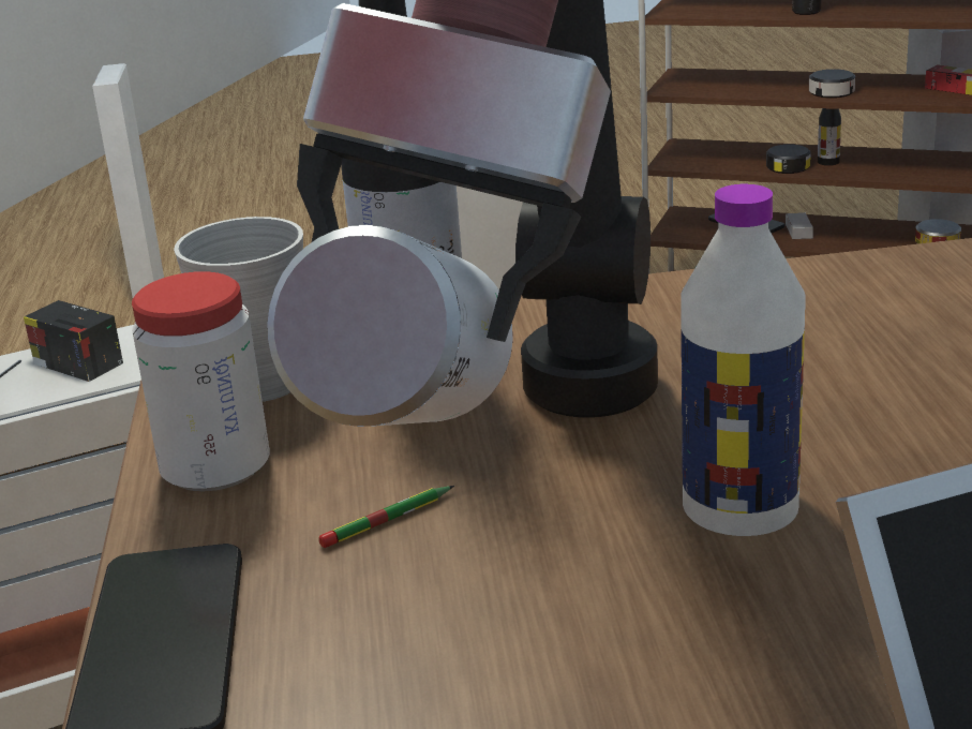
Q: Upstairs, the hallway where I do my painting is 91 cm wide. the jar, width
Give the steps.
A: Distance ~ 85.8 cm
Endpoints: (143, 392), (256, 371)
Size in pixels = sqrt((256 - 143)**2 + (392 - 371)**2) = 115 px
Focal length ~ 1400 px
Actual size = distance * size in pixels / focal length = 85.8 * 115 / 1400 = 7.0 cm
